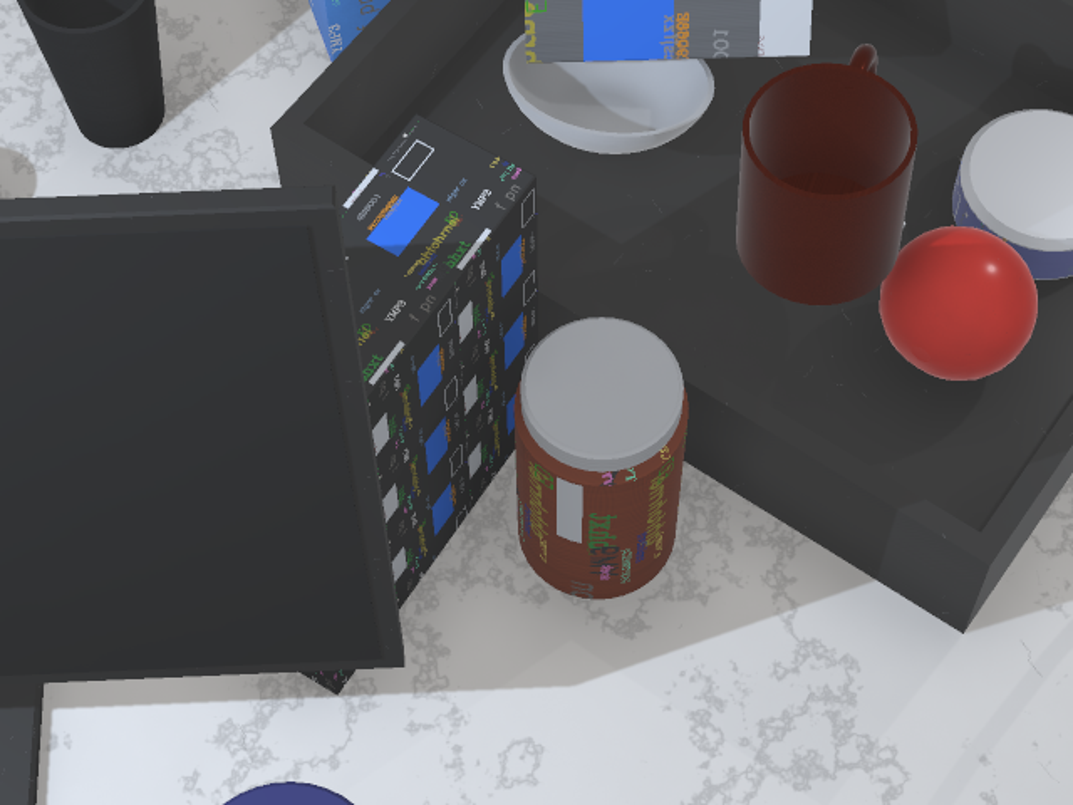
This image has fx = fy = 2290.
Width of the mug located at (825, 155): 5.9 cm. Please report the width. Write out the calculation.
Physical size ≈ 5.9 cm (your figure)
There's nothing to calculate: the width is 5.9 cm.
